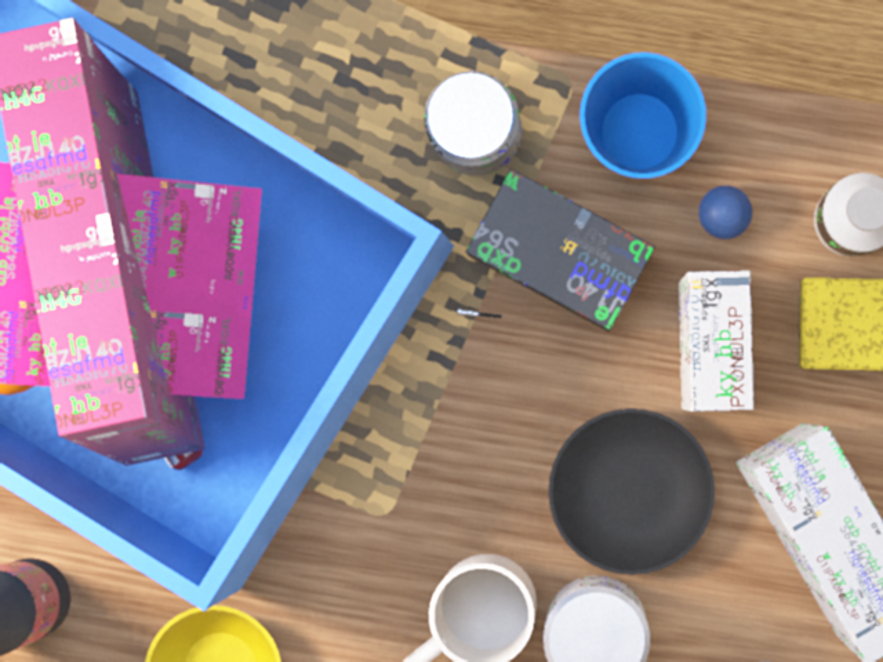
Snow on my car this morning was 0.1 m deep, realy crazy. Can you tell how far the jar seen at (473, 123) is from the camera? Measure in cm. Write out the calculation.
True span ≈ 6.6 cm
Opposite edges: (431, 144), (515, 102)
Span in pixels = sqrt((515 - 431)^2 + (144 - 102)^2) = 94 px
Focal length ≈ 2460 px
Distance = focal length * true span / span in pixels = 2460 * 6.6 / 94 = 172.7 cm
